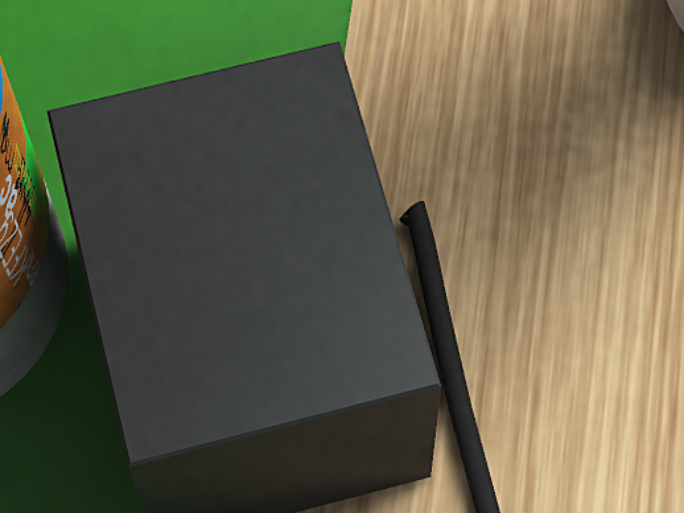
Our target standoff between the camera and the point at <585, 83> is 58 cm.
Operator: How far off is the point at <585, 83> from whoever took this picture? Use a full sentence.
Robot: The scene depth at the point at <585, 83> is 60.6 cm.
